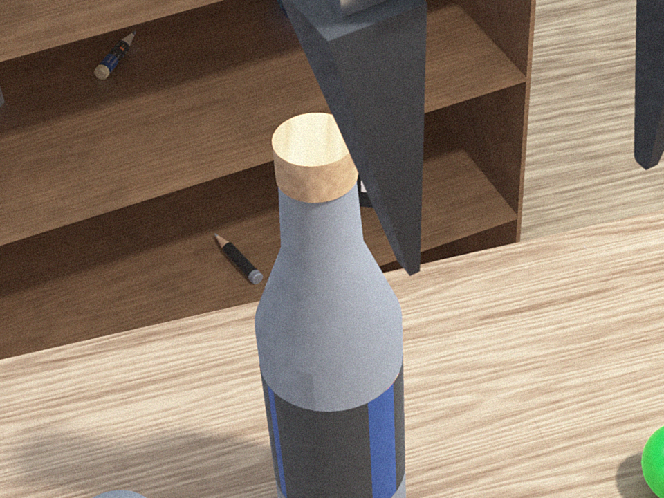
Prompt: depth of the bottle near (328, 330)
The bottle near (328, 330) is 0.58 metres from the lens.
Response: 0.58 metres.

